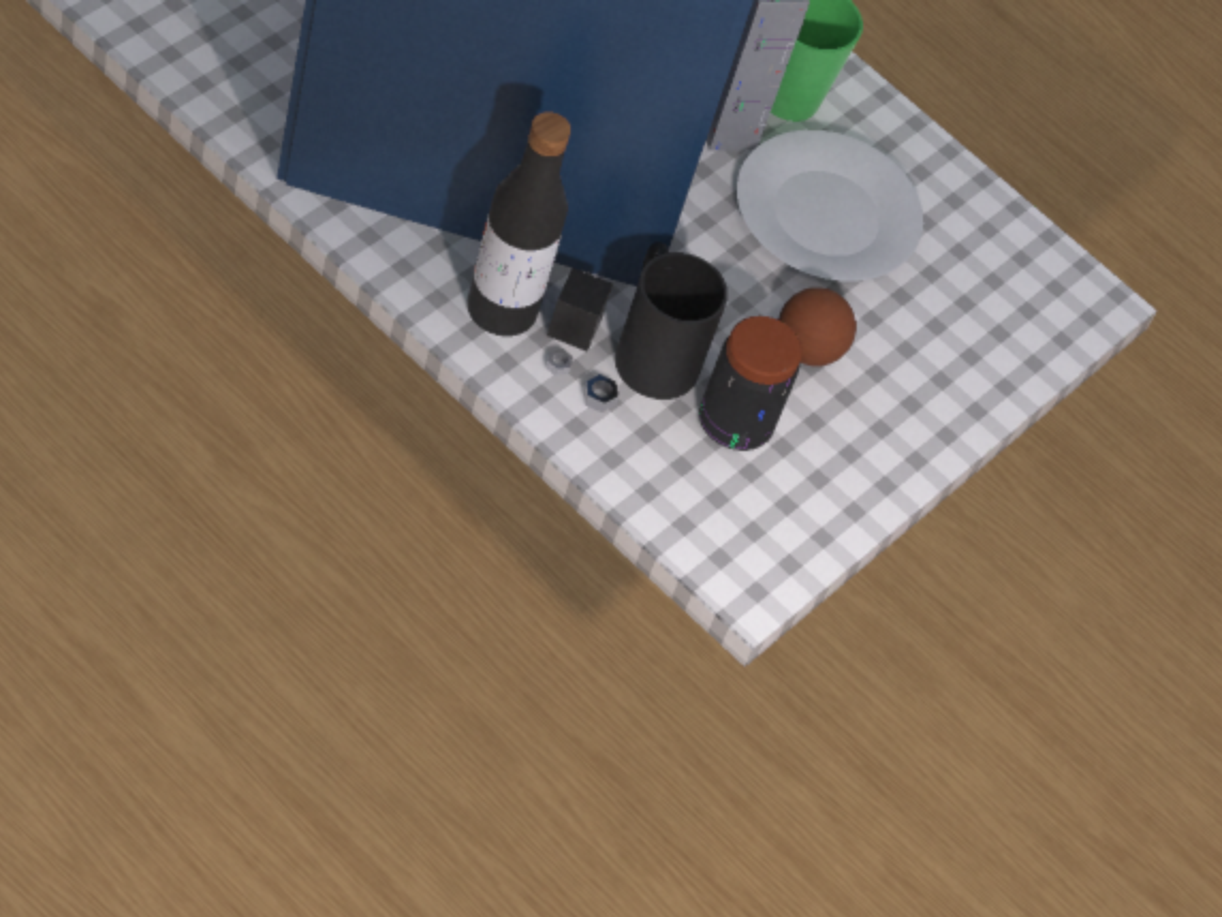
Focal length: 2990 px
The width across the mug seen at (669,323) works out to 0.07 m.
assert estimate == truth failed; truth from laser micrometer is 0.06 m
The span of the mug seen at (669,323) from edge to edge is 0.06 m.
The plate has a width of 0.14 m.
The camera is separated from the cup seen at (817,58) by 2.21 m.
